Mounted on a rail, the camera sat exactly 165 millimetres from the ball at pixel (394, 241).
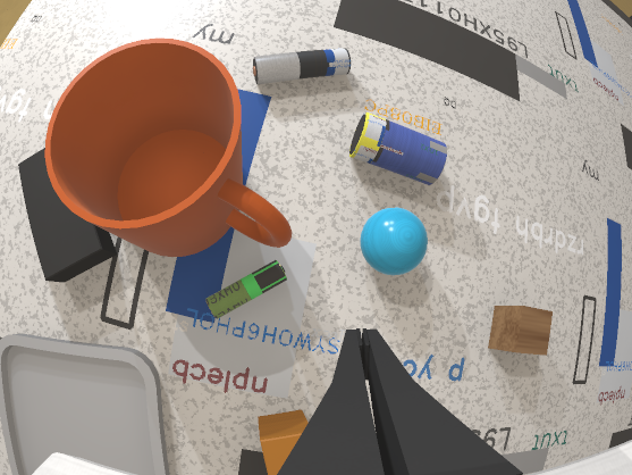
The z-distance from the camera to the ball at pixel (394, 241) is 165 millimetres.
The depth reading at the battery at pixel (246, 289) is 171 millimetres.
